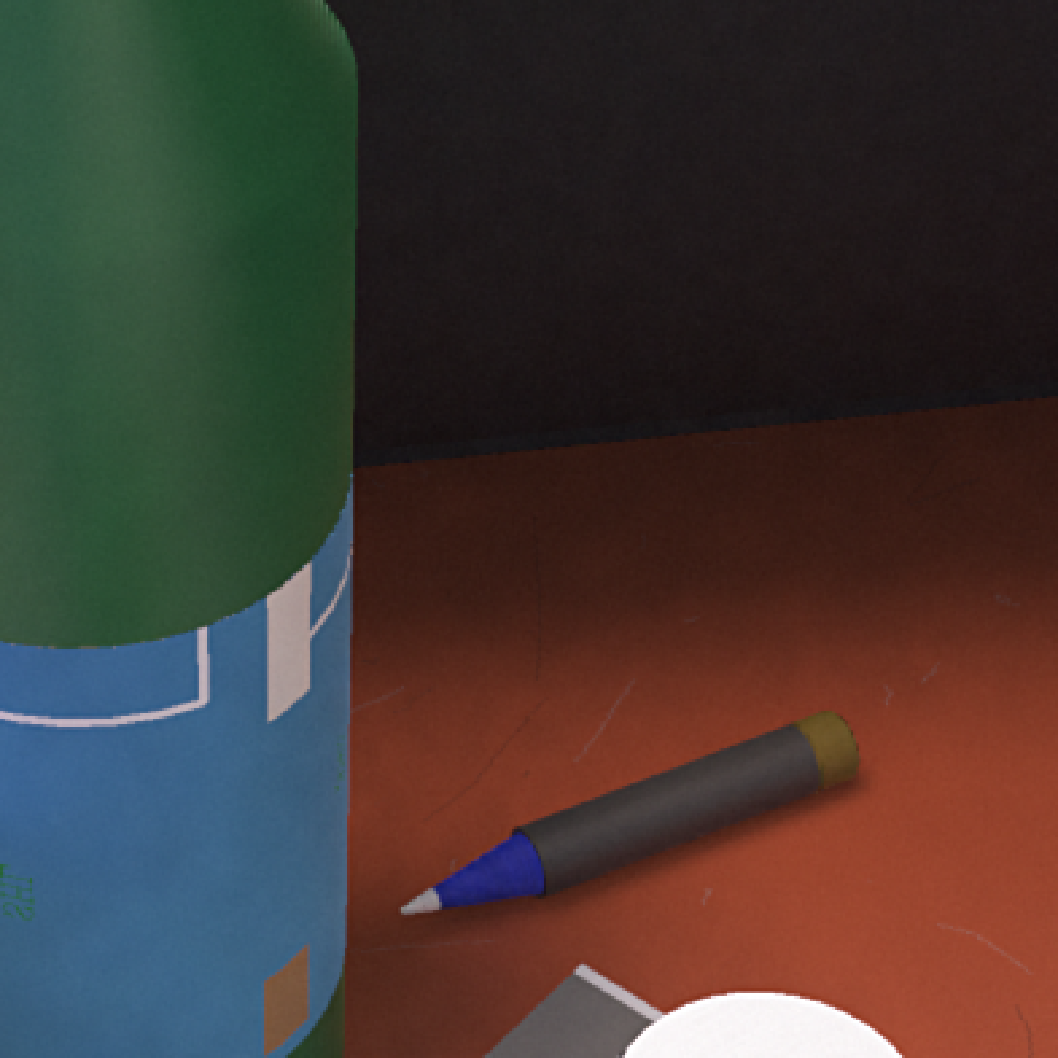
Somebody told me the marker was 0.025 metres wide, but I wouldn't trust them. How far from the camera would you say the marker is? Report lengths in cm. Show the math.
Real size ≈ 1.4 cm
Opposite edges: (615, 789), (641, 857)
Size in the image = sqrt((641 - 615)^2 + (857 - 789)^2) = 73 px
Focal length ≈ 4160 px
Depth = focal length * real size / size in the image = 4160 * 1.4 / 73 = 79.8 cm
